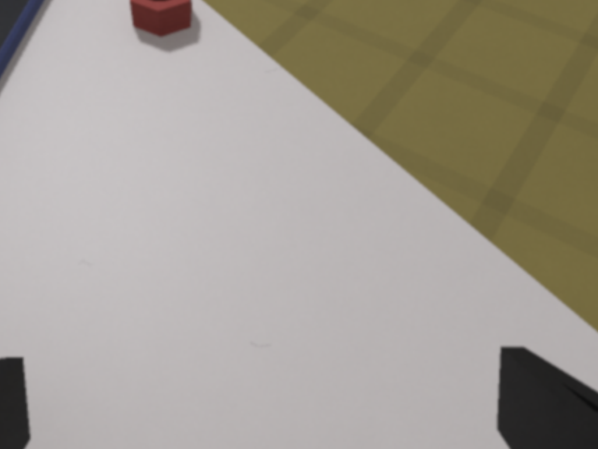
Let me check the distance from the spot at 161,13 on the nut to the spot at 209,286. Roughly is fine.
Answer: Approximately 13cm.
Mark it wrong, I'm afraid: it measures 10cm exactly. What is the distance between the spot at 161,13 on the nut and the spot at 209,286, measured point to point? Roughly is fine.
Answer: 10cm.
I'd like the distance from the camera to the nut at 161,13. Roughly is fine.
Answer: Approximately 21cm.
